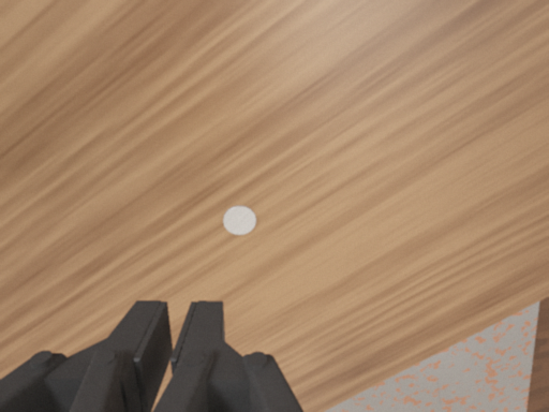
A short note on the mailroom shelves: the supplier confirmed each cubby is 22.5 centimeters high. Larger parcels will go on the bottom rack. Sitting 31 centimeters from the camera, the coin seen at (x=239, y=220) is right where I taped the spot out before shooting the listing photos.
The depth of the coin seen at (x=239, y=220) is 31 centimeters.
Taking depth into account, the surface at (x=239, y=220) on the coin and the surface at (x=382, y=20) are 18.4 centimeters apart.
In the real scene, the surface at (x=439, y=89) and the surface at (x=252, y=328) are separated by 27.8 centimeters, point to point.
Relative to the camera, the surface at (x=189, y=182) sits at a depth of 29.2 centimeters.
